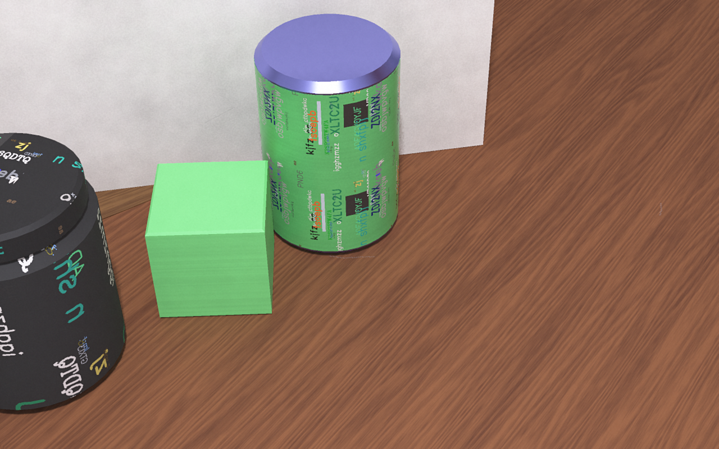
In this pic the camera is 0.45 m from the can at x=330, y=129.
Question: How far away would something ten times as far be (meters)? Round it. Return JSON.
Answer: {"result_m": 4.5}

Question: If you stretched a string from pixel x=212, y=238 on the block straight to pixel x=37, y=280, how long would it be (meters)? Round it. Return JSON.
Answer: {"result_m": 0.08}

